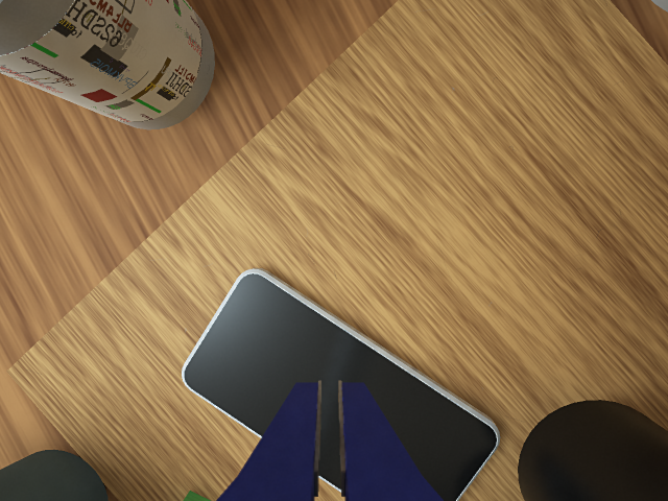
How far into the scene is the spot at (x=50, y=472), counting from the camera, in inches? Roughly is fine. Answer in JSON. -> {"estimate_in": 8}
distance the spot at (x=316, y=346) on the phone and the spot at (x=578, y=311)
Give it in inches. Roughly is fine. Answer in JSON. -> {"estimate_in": 5}
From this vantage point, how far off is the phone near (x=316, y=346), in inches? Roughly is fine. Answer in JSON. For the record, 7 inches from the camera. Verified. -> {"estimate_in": 7}
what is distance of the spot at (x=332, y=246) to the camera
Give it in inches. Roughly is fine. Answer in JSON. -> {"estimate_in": 7}
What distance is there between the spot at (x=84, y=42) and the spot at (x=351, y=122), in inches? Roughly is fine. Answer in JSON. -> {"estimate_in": 4}
